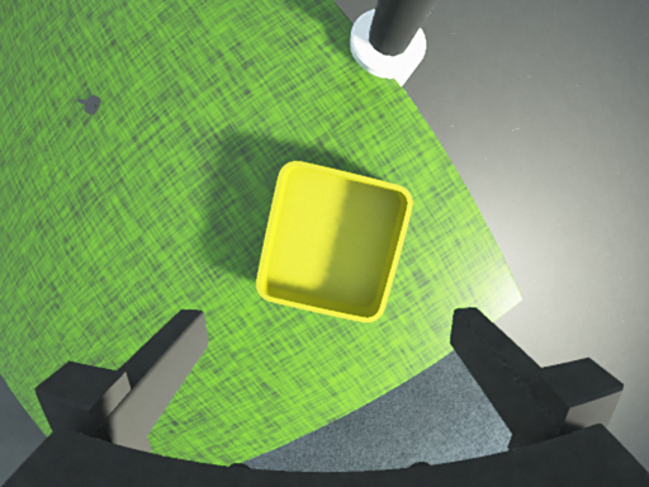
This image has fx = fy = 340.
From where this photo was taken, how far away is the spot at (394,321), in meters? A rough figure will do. 0.41
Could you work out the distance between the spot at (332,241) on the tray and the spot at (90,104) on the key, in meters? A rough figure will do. 0.39
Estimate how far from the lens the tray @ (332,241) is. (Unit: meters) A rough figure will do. 0.39
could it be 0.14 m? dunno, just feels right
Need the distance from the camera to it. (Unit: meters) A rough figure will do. 0.39
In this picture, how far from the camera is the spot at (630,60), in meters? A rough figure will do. 0.9
